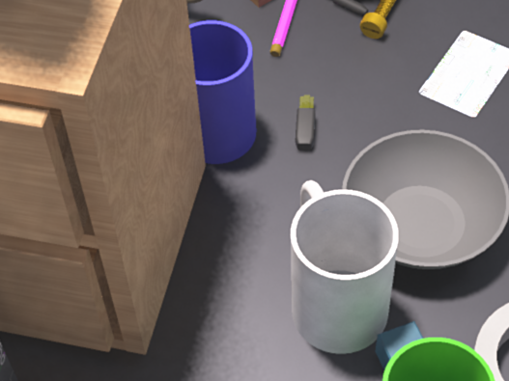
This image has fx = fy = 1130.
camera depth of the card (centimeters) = 99
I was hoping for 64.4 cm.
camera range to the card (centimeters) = 99
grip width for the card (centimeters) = 5.3
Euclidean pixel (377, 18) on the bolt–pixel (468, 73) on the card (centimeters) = 9.4
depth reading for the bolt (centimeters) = 100.2
